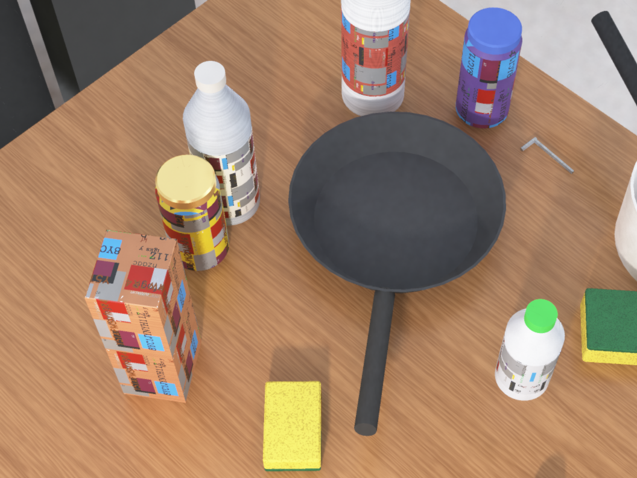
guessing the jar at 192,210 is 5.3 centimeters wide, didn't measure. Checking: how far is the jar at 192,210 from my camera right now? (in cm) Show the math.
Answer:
True size ~ 6.3 cm
Edges: (162, 217), (222, 207)
Apparent size = sqrt((222 - 162)**2 + (217 - 207)**2) = 61 px
Focal length ~ 1120 px
Depth = focal length * true size / apparent size = 1120 * 6.3 / 61 = 115.7 cm
